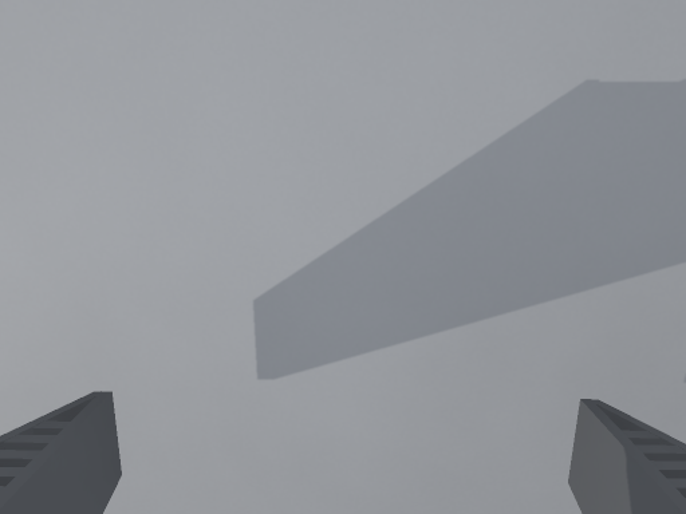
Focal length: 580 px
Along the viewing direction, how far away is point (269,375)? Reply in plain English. Roughly 0.108 metres.
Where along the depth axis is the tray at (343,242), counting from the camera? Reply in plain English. Its depth is about 0.101 metres.
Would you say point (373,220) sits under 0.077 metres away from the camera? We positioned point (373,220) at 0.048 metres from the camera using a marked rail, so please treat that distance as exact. yes
